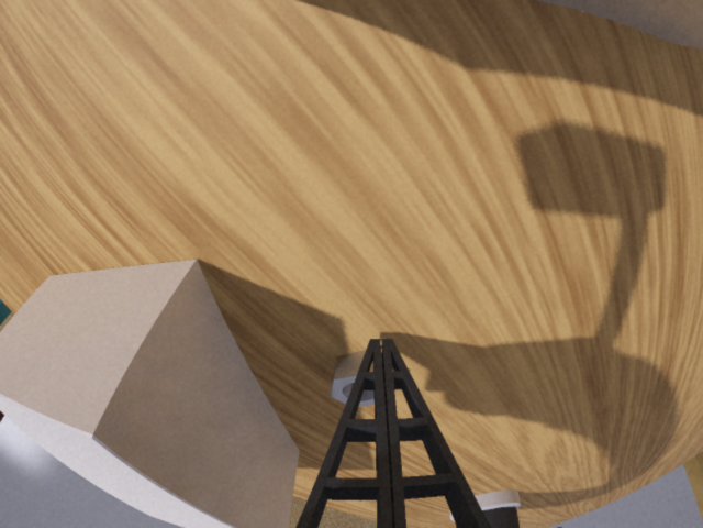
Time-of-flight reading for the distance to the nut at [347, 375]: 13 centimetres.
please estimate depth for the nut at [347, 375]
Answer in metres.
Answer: 0.13 m
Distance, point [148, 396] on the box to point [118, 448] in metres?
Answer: Around 0.02 m
